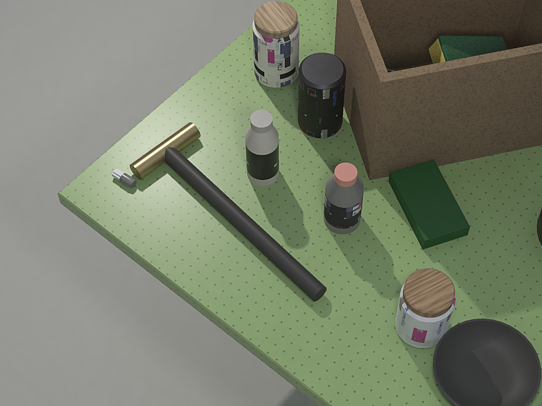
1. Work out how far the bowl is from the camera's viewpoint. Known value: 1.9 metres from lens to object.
1.9 metres
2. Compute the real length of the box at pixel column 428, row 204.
Around 0.17 metres
